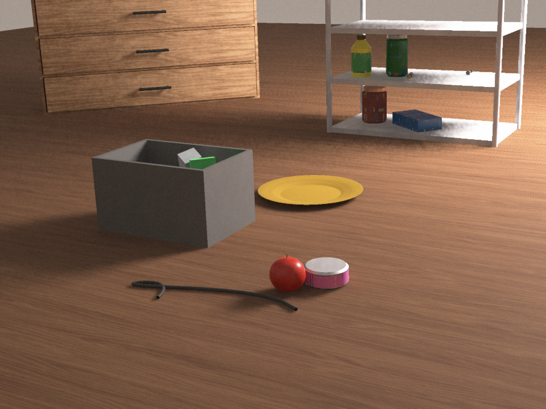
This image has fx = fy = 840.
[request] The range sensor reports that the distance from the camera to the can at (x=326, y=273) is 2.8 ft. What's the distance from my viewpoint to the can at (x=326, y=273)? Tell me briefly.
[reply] 2.8 ft from the camera.
